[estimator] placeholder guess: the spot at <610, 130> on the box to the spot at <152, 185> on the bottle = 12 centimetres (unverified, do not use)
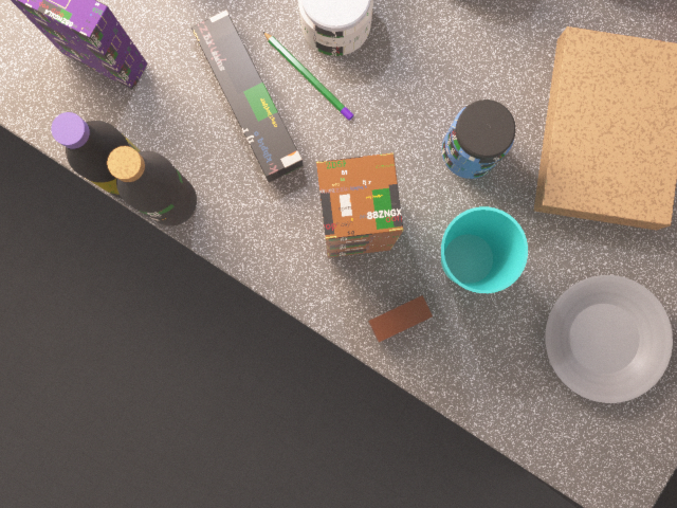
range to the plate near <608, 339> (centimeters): 102
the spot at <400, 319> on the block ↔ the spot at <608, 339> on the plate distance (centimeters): 24
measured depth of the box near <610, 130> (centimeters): 100
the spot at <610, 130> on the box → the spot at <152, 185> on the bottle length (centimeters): 51
